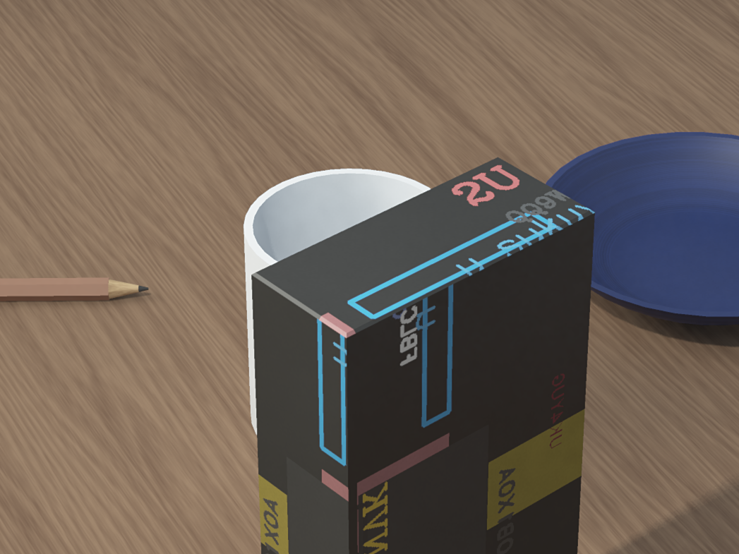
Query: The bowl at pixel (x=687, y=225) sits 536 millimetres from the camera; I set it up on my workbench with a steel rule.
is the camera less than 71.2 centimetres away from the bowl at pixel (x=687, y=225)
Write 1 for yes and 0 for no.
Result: 1
